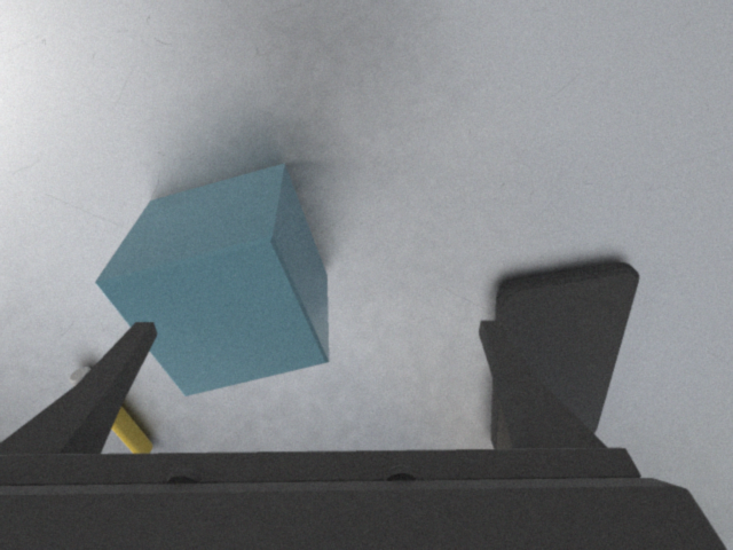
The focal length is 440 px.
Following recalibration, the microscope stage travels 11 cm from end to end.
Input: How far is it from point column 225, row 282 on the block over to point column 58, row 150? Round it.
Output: approximately 9 cm
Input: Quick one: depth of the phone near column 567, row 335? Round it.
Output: approximately 24 cm
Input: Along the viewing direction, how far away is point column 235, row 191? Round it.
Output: approximately 17 cm
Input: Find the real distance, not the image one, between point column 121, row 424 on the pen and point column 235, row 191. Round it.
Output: approximately 17 cm
